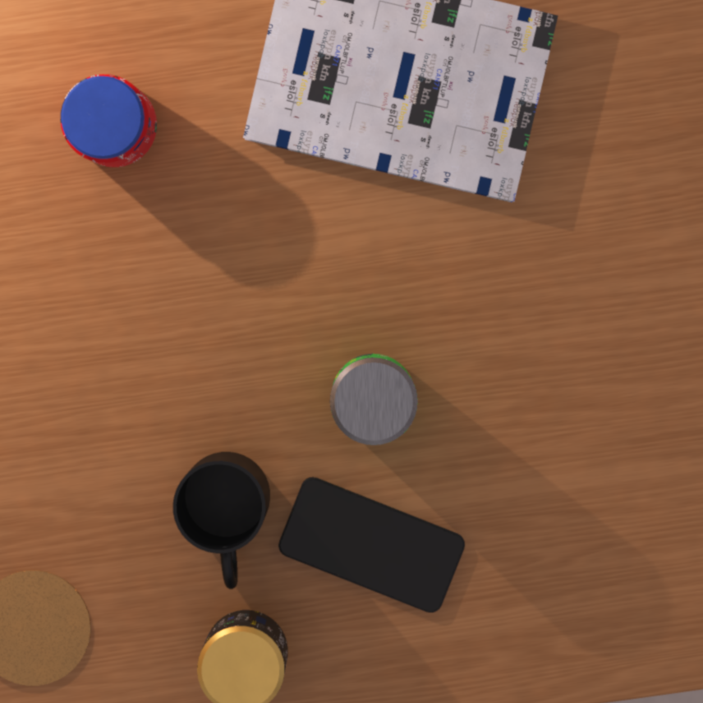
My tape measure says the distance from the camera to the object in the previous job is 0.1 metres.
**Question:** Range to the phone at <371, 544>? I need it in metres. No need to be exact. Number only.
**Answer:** 2.2

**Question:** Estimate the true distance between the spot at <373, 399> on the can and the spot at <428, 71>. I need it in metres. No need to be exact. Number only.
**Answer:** 0.3

